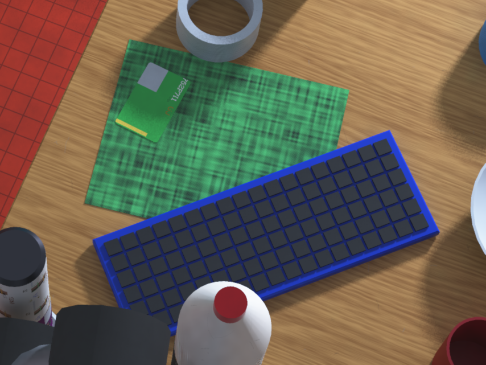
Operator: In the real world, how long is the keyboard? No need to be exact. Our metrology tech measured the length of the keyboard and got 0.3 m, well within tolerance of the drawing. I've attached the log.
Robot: 0.3 m
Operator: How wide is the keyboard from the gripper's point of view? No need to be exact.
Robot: 0.1 m
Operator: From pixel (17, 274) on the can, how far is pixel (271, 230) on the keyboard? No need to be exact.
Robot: 0.4 m
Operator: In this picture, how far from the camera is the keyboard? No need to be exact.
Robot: 1.6 m
